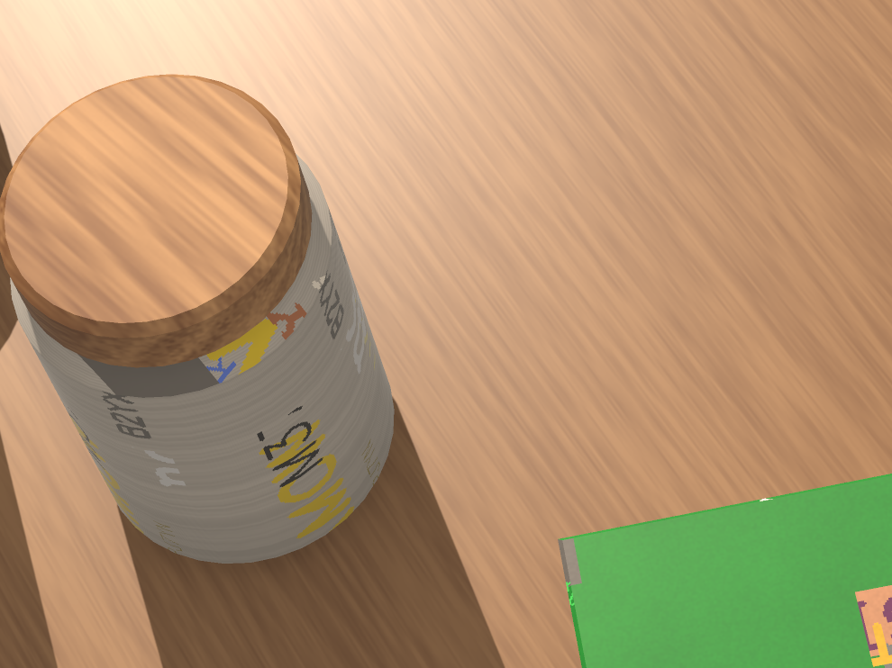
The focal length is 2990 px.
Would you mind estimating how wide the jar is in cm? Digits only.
6
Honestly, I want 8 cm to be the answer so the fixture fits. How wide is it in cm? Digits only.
6
